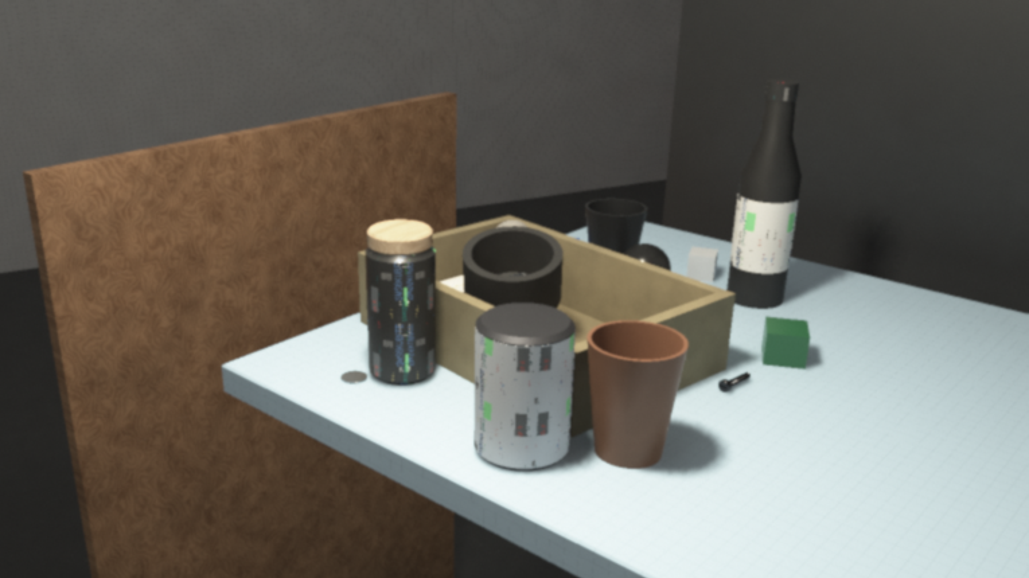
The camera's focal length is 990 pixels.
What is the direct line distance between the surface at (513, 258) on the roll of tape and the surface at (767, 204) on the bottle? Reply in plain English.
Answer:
Roughly 0.268 meters.
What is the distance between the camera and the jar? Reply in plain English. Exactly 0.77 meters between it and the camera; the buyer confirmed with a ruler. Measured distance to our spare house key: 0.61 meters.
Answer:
0.77 meters from the camera.
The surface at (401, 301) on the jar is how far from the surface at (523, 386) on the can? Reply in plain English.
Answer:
It comes to 0.156 meters.
